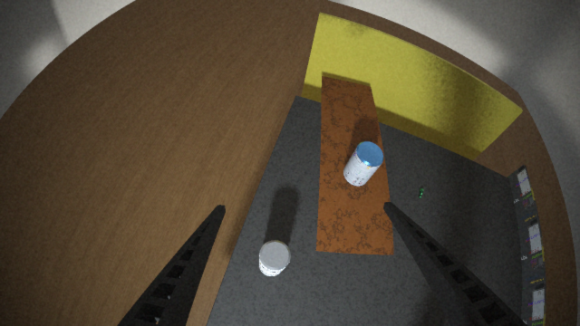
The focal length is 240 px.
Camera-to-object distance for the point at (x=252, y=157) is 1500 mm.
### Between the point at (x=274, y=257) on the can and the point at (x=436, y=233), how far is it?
439 mm

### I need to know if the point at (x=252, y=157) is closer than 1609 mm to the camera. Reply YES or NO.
YES

